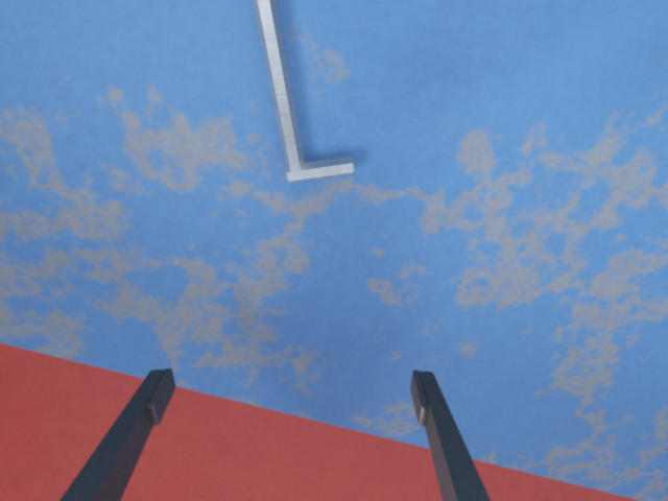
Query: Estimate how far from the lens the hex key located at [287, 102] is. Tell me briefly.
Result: 16.7cm from the camera.
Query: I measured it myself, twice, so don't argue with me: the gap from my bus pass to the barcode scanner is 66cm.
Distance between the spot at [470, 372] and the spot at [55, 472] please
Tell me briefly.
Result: ~48.3cm
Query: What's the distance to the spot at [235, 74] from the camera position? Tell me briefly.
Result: Maybe 16.7cm.
